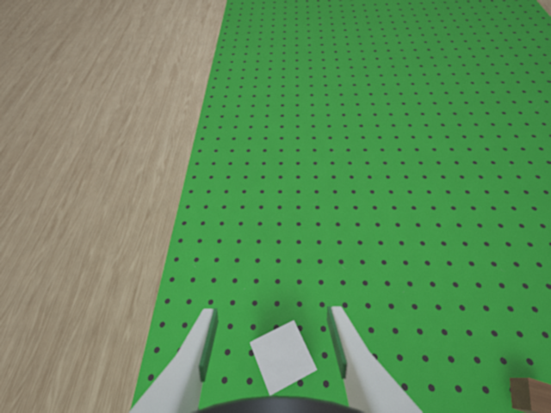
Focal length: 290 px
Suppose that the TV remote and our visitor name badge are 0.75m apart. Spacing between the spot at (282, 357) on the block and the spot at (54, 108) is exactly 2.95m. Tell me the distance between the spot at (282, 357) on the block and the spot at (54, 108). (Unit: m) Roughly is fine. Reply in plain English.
It's 2.95m.

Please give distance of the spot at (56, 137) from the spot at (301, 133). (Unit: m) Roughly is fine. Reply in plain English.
2.4m

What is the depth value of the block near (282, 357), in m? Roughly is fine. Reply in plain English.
0.38m from the camera.

